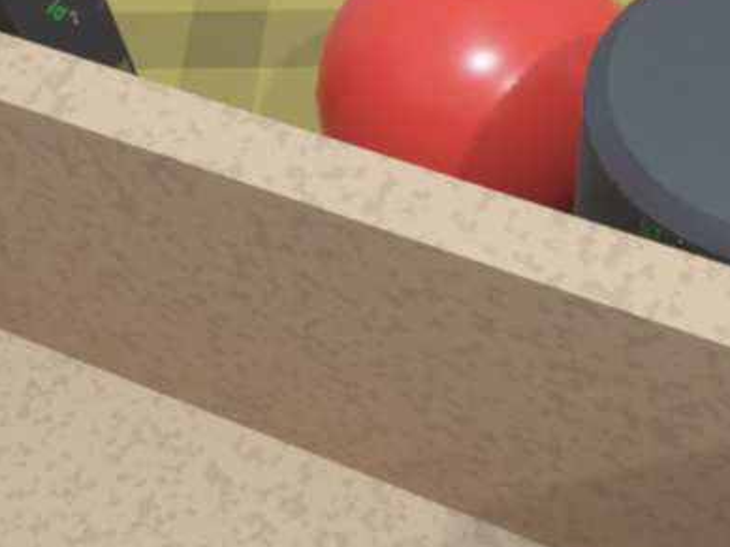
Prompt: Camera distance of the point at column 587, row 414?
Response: The point at column 587, row 414 has a depth from the camera of 20.3 centimeters.

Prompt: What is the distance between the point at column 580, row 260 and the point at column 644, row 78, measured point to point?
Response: The Euclidean distance from the point at column 580, row 260 to the point at column 644, row 78 measures 4.9 centimeters.

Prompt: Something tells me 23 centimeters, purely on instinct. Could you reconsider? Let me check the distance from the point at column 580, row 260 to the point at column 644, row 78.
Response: The direct distance between the point at column 580, row 260 and the point at column 644, row 78 works out to 4.9 centimeters.

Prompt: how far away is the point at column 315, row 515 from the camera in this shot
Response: The z-distance from the camera to the point at column 315, row 515 is 28.1 centimeters.

